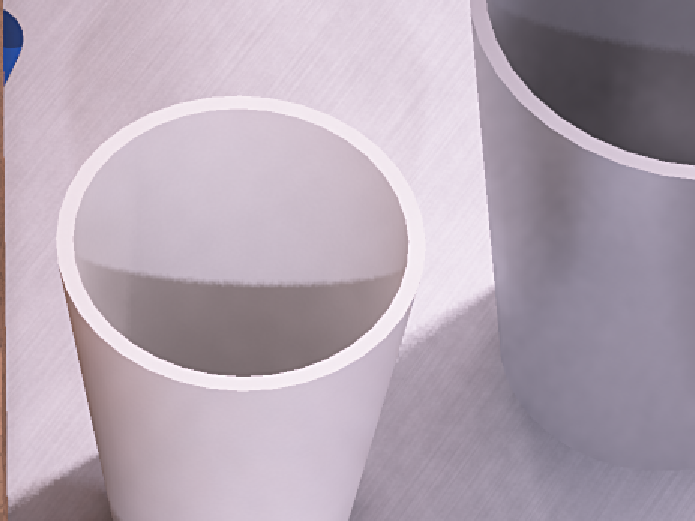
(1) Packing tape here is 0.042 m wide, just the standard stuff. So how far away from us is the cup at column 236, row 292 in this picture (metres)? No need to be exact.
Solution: 0.95 m
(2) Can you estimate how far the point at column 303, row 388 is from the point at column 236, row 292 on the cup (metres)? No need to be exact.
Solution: 0.07 m
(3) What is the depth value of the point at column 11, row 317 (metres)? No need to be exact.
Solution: 0.99 m
